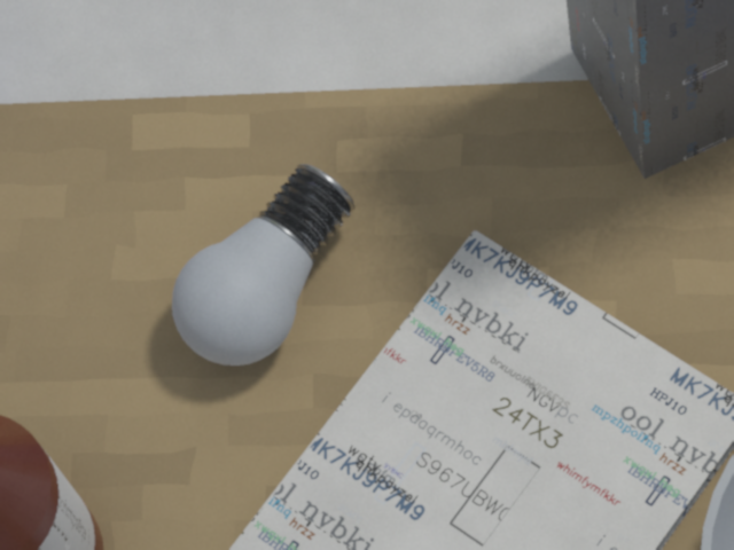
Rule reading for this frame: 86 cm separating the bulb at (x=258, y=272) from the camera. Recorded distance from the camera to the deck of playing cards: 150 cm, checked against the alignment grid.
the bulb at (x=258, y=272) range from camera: 86 cm
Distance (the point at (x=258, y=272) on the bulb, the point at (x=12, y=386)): 10 cm
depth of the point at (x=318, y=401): 88 cm
